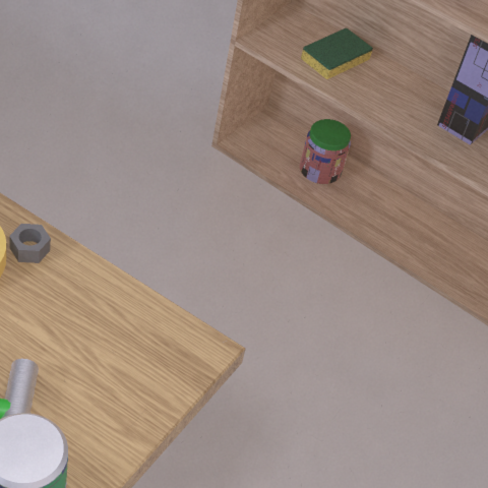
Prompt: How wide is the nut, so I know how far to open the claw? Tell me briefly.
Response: I'd put it at 0.04 metres.

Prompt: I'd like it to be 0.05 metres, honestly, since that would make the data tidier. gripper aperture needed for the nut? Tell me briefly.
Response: Maybe 0.04 metres.

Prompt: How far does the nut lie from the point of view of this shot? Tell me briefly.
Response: The nut sits about 1.2 metres away.

